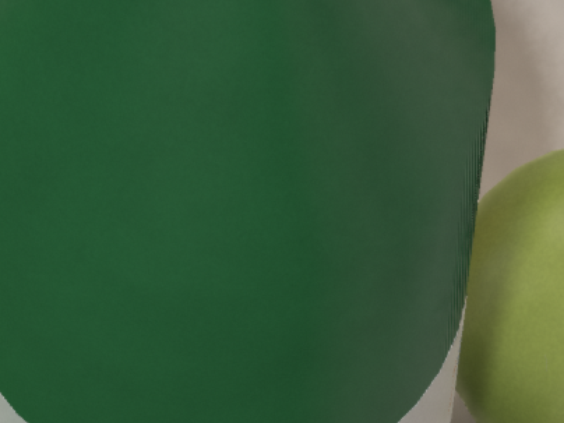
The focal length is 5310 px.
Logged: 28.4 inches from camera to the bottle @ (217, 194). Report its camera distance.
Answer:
That's 28.4 inches.
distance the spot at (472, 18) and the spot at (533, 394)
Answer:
6.9 inches
